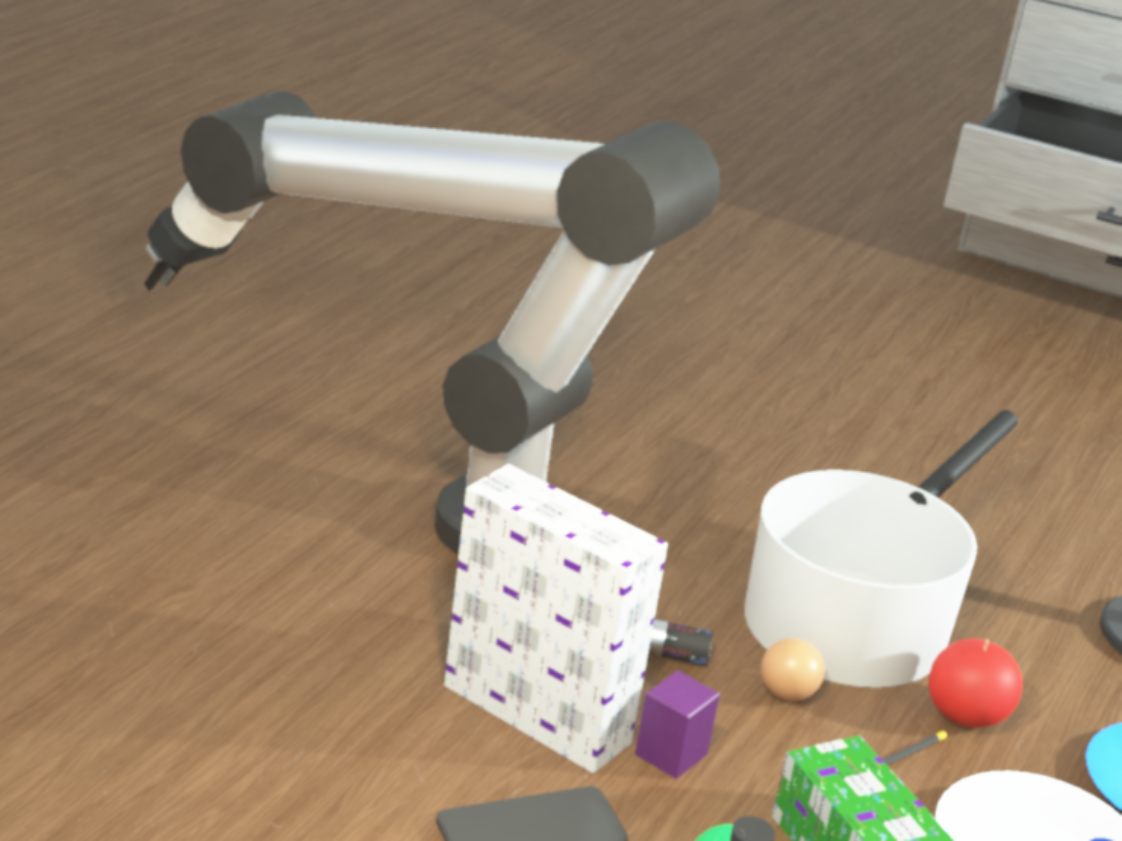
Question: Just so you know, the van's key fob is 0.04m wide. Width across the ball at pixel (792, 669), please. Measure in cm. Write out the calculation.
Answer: Distance ≈ 171.0 cm
Opposite edges: (760, 669), (822, 669)
Span in pixels = 822 - 760 = 62 px
Focal length ≈ 1890 px
Real span = distance × span in pixels / focal length = 171.0 × 62 / 1890 = 5.6 cm
